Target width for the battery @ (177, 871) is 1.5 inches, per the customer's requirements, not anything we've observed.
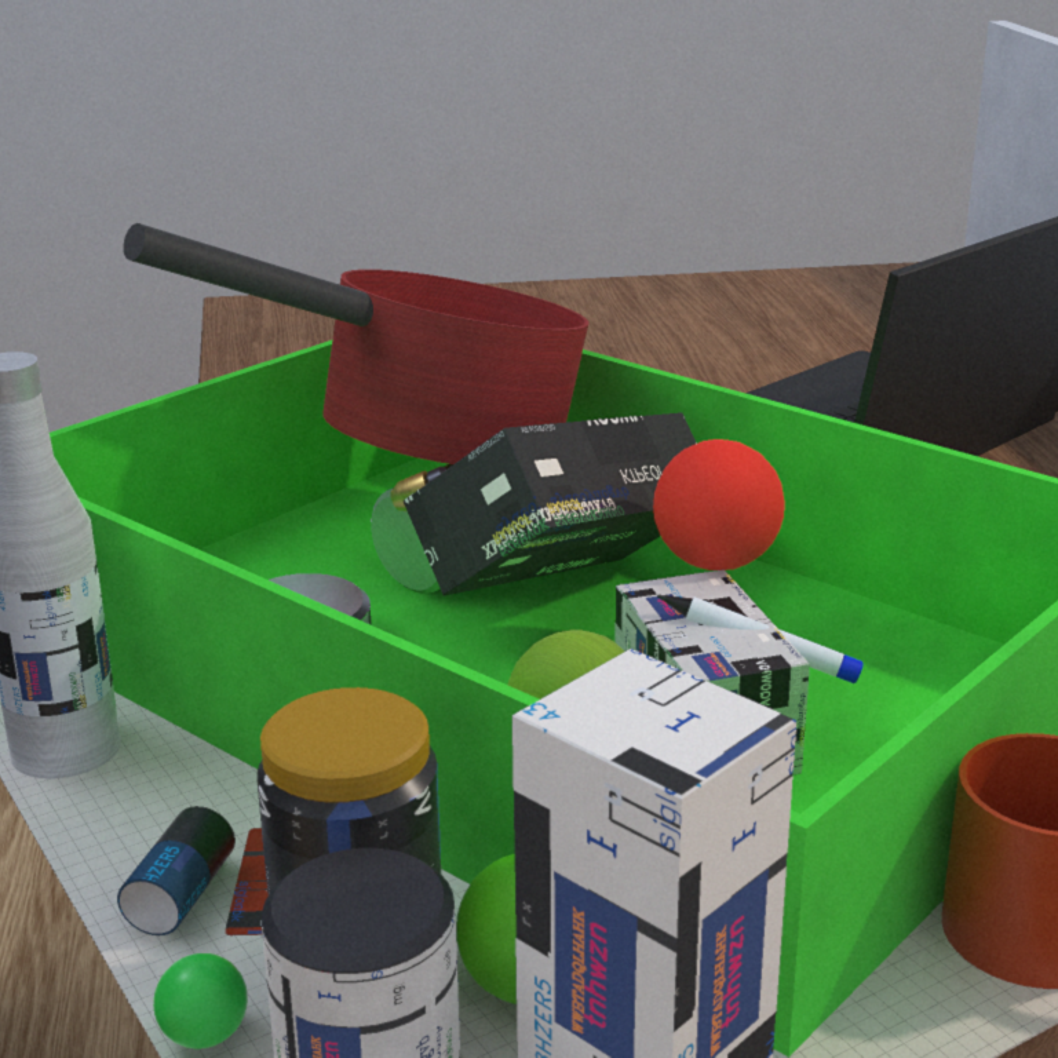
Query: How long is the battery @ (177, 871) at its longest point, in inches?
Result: About 2.6 inches
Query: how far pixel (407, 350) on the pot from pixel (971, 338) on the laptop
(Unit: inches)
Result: About 17.5 inches
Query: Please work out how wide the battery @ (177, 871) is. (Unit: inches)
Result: About 1.2 inches
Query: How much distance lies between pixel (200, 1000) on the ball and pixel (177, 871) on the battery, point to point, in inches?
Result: About 3.8 inches
